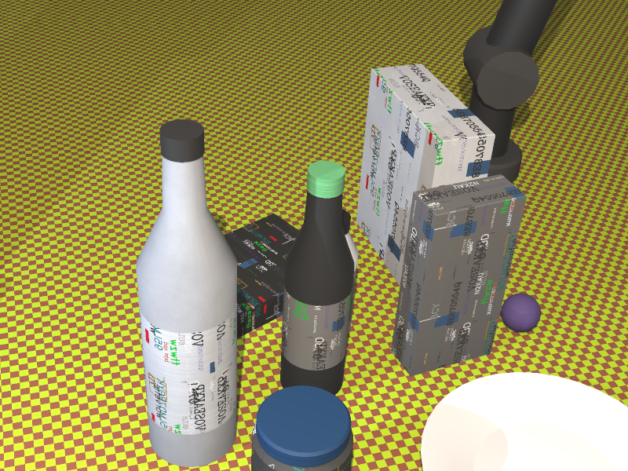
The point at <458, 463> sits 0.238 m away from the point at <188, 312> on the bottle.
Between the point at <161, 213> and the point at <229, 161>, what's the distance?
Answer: roughly 0.458 m
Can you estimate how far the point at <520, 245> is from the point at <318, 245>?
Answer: roughly 0.339 m
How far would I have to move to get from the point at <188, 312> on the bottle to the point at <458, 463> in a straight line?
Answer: 0.238 m
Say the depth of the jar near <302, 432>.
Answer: roughly 0.55 m
